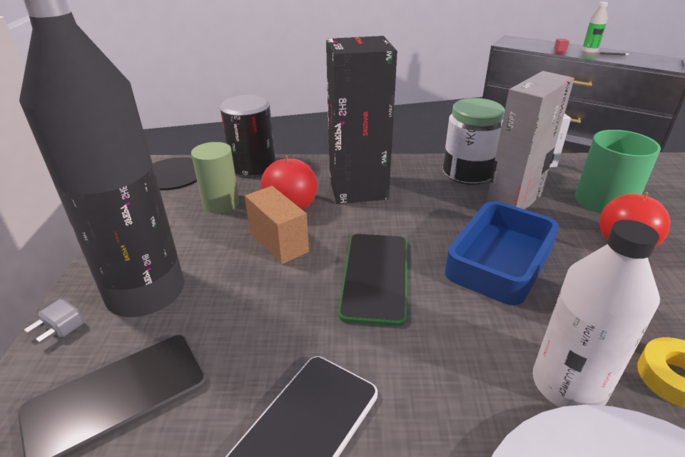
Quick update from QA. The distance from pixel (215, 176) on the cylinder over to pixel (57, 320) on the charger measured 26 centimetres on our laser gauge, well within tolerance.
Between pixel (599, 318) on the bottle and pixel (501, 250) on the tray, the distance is 25 centimetres.
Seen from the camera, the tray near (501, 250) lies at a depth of 60 centimetres.
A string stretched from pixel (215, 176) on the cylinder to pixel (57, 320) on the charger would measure 26 centimetres.
